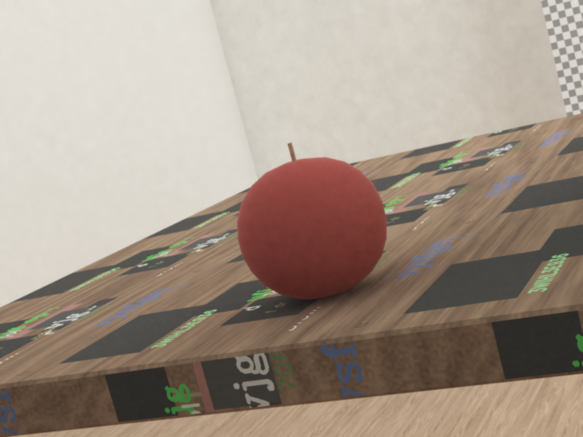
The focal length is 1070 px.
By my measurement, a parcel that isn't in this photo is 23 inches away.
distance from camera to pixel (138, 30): 162 inches.
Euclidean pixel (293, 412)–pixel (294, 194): 91 inches.
